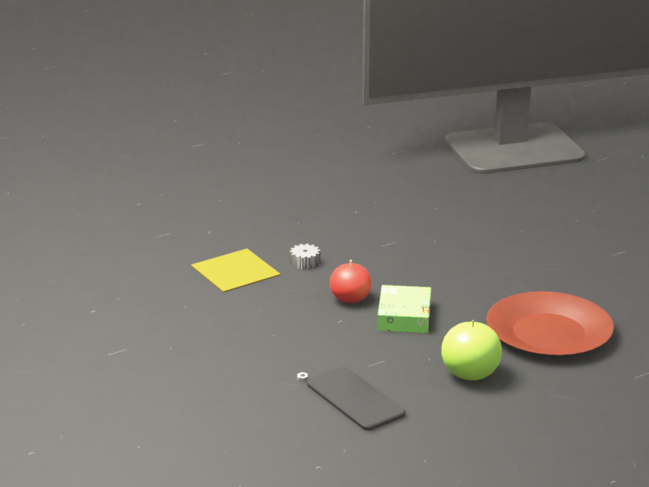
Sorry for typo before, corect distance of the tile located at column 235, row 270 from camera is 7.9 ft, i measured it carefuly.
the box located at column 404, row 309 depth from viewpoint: 7.4 ft.
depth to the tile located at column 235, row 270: 7.9 ft.
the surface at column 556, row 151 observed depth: 9.2 ft.
